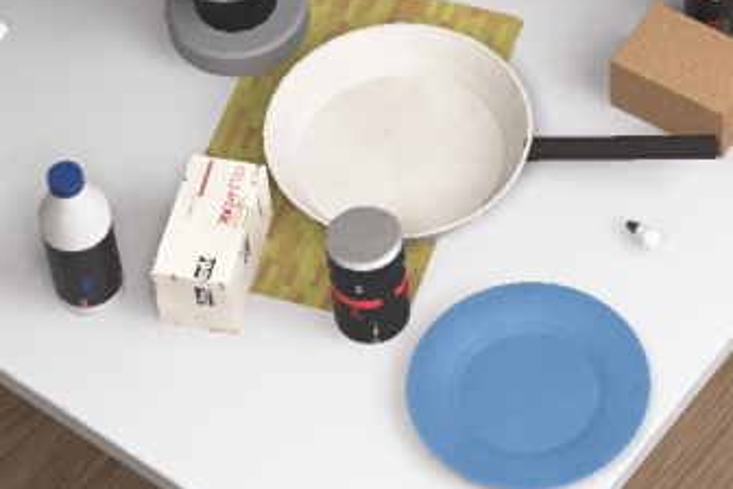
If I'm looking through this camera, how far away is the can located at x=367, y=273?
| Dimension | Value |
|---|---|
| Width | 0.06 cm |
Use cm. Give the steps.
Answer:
0.06 cm can't be right, so I'll go by the picture.
Real size ≈ 6.4 cm
Edge pixels: (329, 280), (405, 270)
Size in the image = sqrt((405 - 329)^2 + (280 - 270)^2) = 77 px
Focal length ≈ 3160 px
Distance = focal length * real size / size in the image = 3160 * 6.4 / 77 = 262.6 cm
